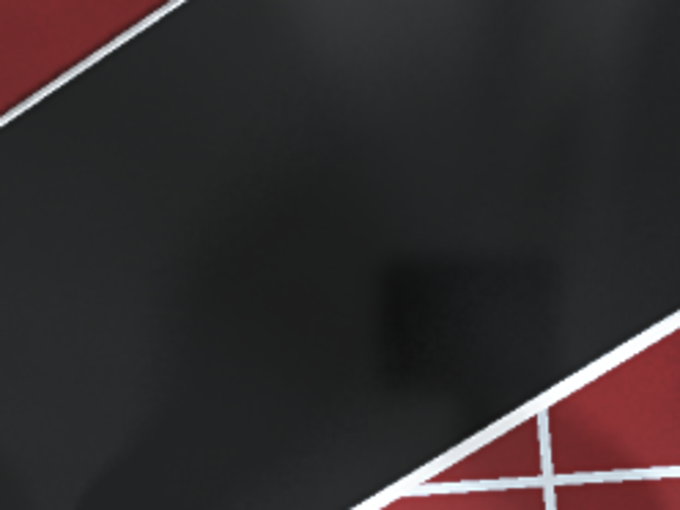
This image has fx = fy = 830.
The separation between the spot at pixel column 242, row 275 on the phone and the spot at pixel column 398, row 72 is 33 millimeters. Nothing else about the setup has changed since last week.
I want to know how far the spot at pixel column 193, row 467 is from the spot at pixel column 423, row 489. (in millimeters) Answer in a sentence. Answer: As the crow flies, the spot at pixel column 193, row 467 to the spot at pixel column 423, row 489 is 31 mm.
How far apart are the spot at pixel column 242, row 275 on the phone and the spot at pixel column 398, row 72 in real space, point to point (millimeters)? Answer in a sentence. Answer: The segment joining the spot at pixel column 242, row 275 on the phone and the spot at pixel column 398, row 72 has a length of 33 mm.
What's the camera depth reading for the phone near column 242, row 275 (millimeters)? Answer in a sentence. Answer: The z-distance from the camera to the phone near column 242, row 275 is 110 mm.
